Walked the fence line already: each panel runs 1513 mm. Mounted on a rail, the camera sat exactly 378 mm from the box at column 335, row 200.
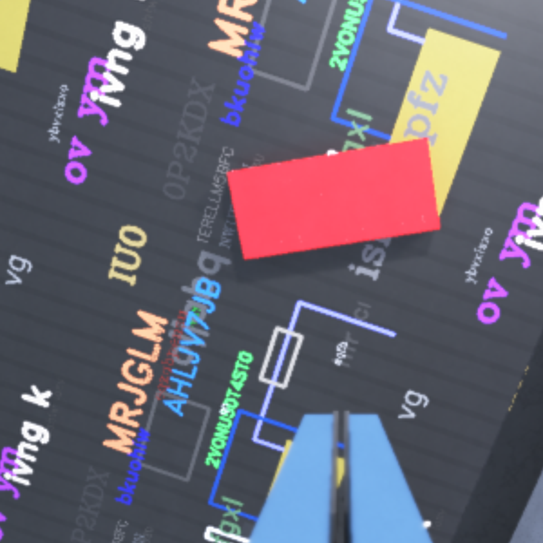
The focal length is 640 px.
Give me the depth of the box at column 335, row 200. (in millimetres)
378

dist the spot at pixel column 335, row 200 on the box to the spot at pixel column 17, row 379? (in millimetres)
263

